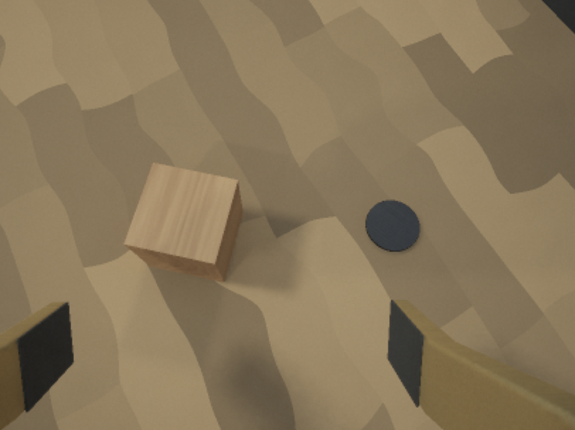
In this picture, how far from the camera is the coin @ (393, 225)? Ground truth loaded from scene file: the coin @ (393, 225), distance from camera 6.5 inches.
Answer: 6.5 inches.
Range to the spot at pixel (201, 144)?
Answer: That's 6.9 inches.
